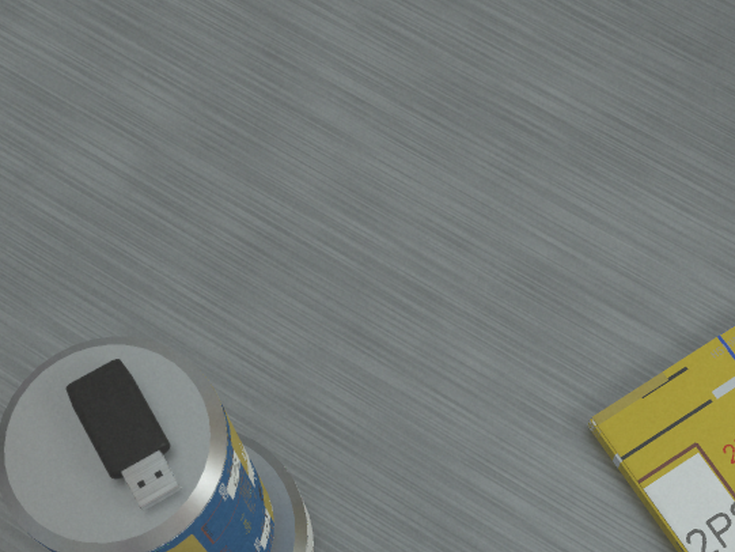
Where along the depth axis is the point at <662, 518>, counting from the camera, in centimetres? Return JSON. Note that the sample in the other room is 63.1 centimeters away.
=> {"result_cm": 51.4}
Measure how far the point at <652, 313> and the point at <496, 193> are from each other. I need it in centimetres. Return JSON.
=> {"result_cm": 8.4}
